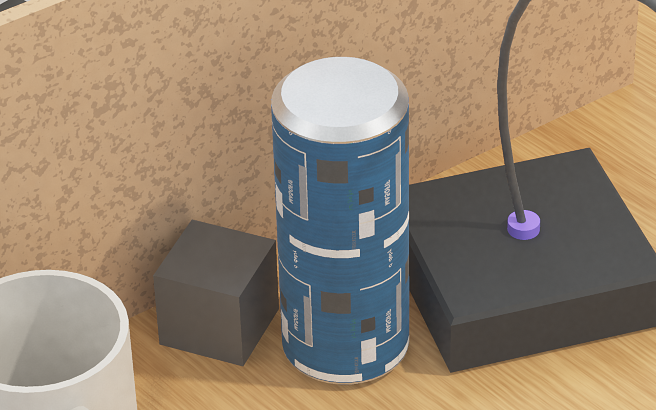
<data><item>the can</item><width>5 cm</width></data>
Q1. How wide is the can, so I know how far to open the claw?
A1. 5 cm, going by the figure you gave.

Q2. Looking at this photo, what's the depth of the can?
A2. It's 91 cm away.

